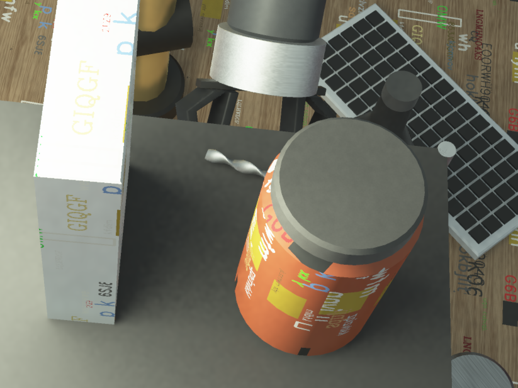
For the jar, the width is 70 mm.
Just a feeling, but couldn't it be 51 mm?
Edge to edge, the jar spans 70 mm.
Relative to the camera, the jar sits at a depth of 486 mm.
